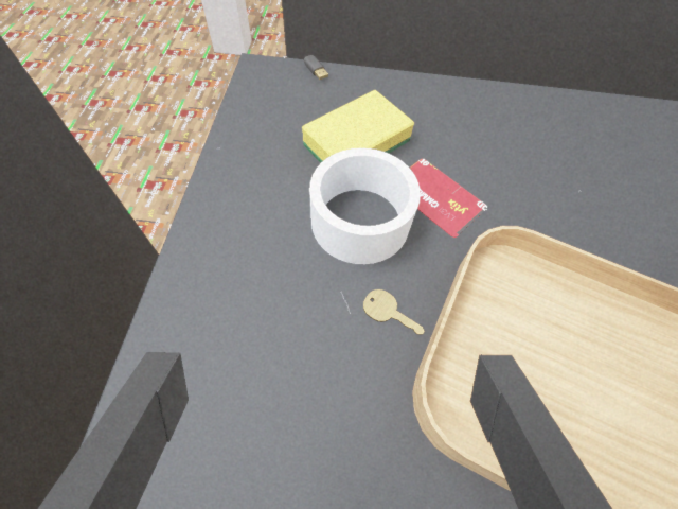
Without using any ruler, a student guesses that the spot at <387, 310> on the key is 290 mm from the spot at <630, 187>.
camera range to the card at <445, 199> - 388 mm
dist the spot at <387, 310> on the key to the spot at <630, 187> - 298 mm
